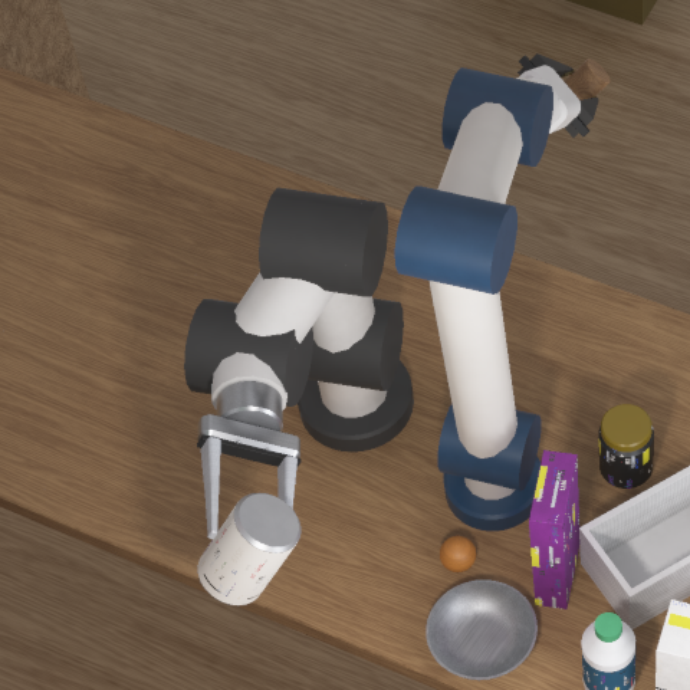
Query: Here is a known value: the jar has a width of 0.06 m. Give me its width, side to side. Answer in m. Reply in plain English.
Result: The physical width of the jar comes out to 0.06 m.
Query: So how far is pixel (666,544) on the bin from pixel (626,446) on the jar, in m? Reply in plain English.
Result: Measured in 3D, the distance from pixel (666,544) on the bin to pixel (626,446) on the jar is 0.12 m.
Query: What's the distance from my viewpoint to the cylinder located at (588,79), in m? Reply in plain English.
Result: The camera is separated from the cylinder located at (588,79) by 2.41 m.
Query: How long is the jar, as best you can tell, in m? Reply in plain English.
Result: The true length of the jar, not its pixel size, is 0.1 m.
